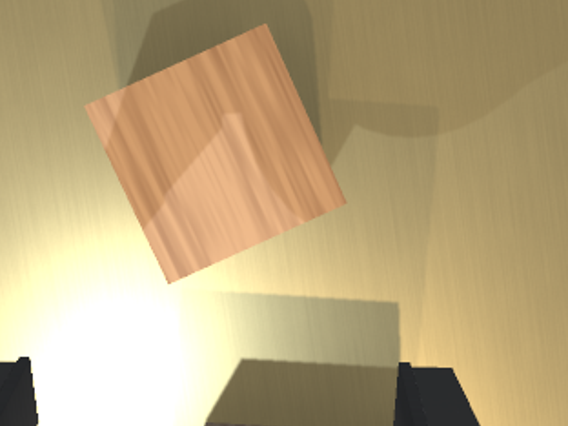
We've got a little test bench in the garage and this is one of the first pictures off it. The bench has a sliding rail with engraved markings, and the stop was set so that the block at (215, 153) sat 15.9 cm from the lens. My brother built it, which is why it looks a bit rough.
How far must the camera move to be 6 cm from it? That comes to 9.9 cm.
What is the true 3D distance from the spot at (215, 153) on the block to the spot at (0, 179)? I get 8.1 cm.
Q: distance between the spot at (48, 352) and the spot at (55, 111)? 7.3 cm
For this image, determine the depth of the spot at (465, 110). It's 20.7 cm away.
